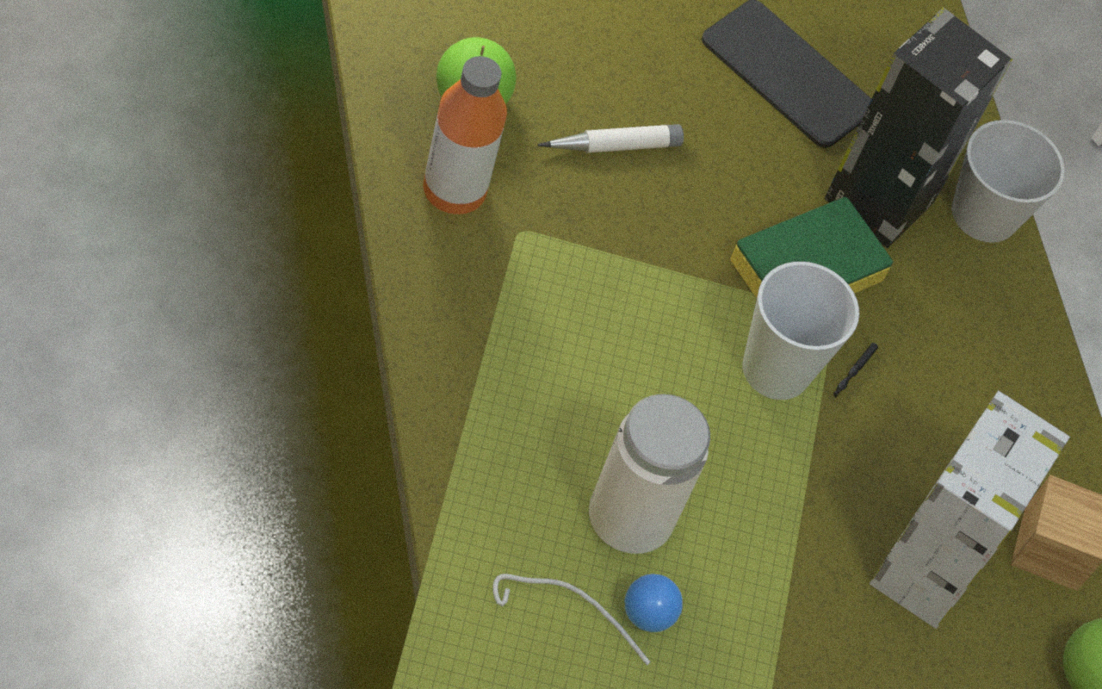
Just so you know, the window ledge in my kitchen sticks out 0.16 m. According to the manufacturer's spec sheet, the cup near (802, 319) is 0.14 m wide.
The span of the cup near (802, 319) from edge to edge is 0.14 m.
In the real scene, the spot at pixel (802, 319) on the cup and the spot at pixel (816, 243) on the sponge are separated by 0.11 m, point to point.
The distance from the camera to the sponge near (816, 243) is 2.3 m.
